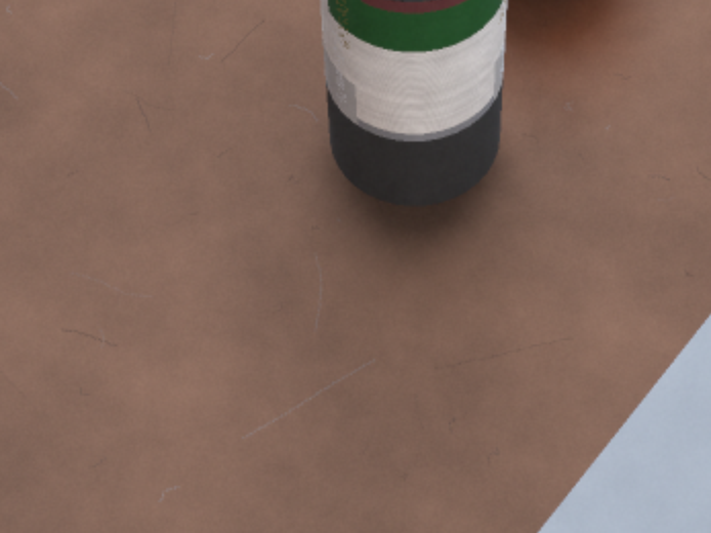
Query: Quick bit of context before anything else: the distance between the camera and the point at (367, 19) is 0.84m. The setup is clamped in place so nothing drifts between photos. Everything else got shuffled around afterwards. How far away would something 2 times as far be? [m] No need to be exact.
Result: 1.68m
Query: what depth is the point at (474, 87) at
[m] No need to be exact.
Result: Approximately 0.88m
